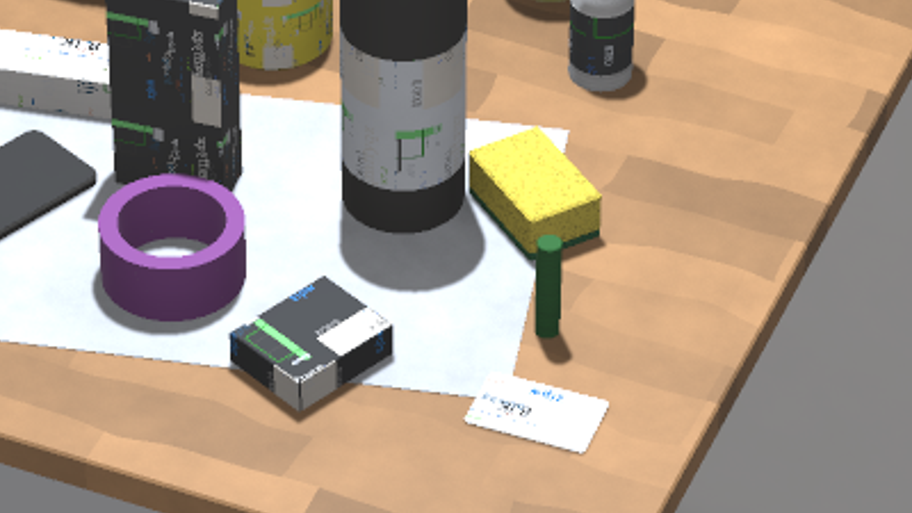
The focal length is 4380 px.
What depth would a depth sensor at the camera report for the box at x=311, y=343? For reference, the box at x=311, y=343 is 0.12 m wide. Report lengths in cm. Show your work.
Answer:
Actual size = 12.0 cm, as given
Opposite edges: (255, 378), (367, 308)
Apparent size = √((367 - 255)² + (378 - 308)²) = 132 px
Depth = focal length · actual size / apparent size = 4380 · 12.0 / 132 = 398.2 cm
